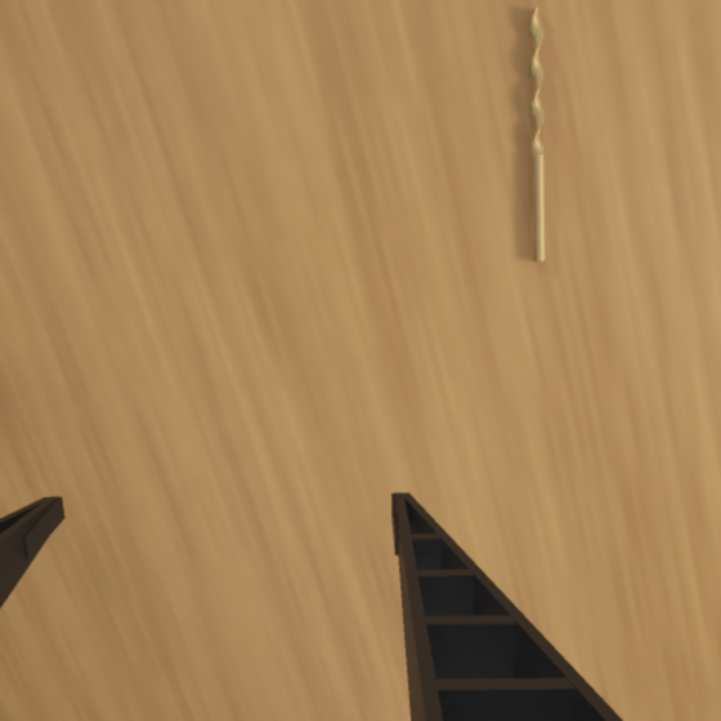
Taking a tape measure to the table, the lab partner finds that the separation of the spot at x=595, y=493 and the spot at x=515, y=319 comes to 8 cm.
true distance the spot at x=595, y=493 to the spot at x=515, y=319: 8 cm
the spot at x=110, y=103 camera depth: 25 cm
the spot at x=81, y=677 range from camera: 31 cm
